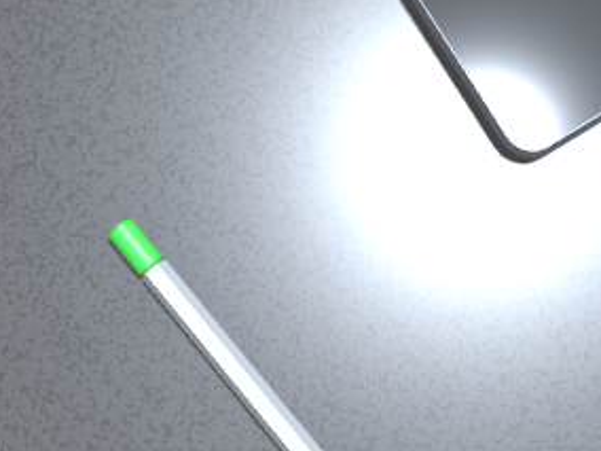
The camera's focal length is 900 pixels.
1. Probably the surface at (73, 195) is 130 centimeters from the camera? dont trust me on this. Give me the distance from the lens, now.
24.8 centimeters
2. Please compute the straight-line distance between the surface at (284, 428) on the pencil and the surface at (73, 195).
8.3 centimeters
